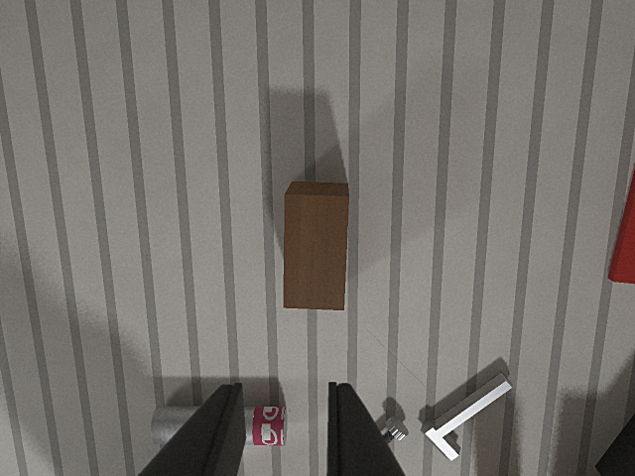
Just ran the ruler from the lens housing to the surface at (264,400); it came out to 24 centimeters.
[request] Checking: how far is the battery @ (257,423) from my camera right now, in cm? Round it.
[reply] Around 23 centimeters
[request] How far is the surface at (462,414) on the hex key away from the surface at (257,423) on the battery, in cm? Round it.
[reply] Around 9 centimeters
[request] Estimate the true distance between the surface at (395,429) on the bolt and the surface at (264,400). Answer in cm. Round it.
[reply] Around 6 centimeters
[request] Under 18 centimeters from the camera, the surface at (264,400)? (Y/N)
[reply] N
